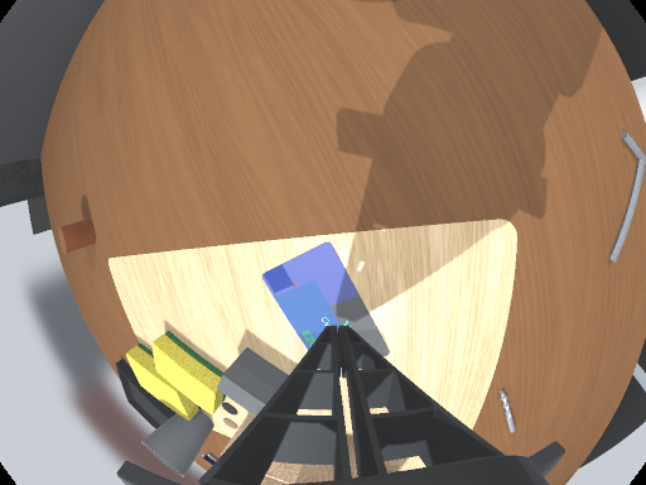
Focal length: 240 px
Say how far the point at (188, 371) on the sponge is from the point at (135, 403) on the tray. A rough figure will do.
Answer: Estimated: 49 cm.
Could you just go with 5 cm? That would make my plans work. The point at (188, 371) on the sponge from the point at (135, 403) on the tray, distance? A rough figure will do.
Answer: Approximately 49 cm.
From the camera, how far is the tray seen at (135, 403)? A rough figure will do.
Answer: Maybe 39 cm.
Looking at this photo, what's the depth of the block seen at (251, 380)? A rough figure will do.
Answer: I'd estimate 16 cm.
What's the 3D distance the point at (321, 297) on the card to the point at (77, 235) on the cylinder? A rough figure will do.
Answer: About 33 cm, straight-line.
